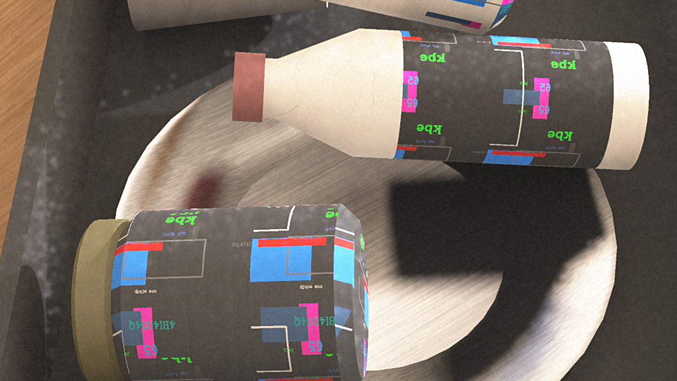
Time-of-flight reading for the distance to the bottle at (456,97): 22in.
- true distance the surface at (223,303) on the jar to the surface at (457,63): 6in
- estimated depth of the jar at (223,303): 18.8in
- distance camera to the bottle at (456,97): 22in
